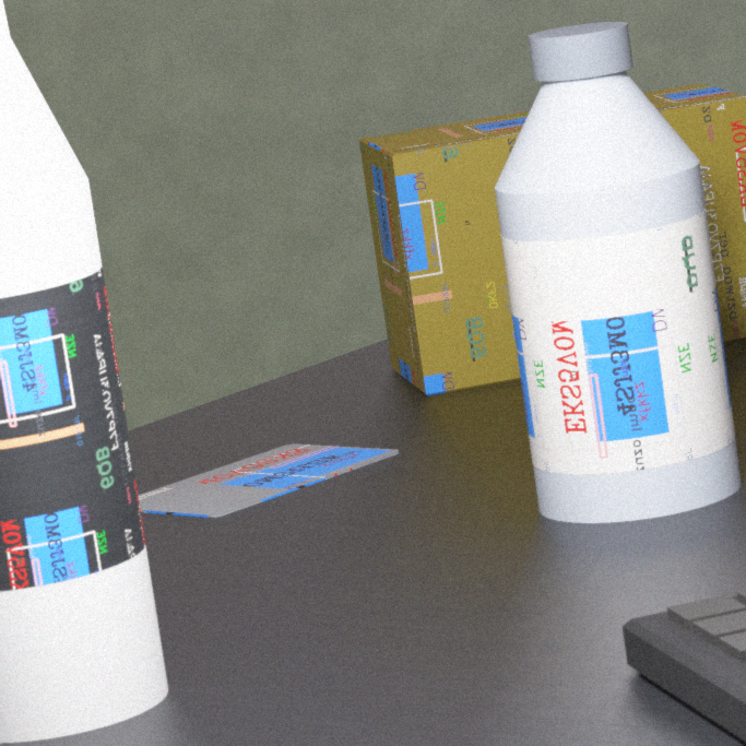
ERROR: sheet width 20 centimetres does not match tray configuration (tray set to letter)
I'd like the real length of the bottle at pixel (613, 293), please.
About 15 centimetres
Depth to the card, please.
About 128 centimetres
